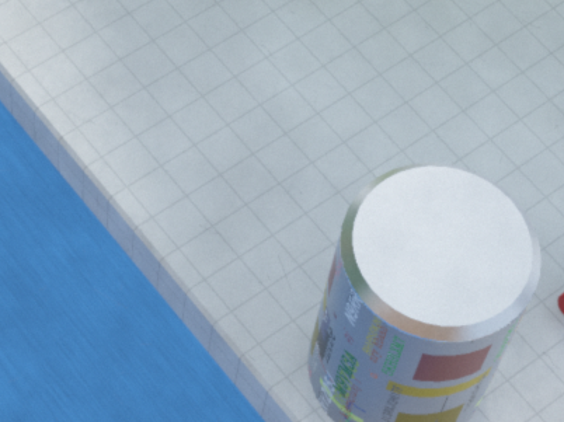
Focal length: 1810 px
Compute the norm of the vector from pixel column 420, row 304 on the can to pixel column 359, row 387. 64 millimeters
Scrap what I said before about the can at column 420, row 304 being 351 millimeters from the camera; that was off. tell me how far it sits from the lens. 643 millimeters
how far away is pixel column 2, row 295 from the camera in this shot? 1435 millimeters
